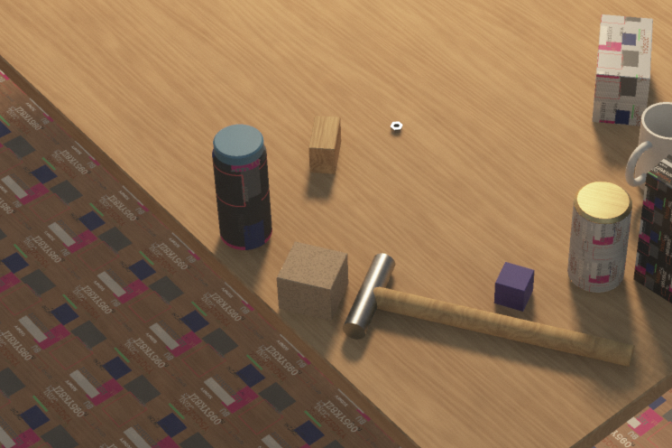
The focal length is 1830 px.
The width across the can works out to 0.06 m.
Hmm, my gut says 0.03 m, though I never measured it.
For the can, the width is 0.06 m.
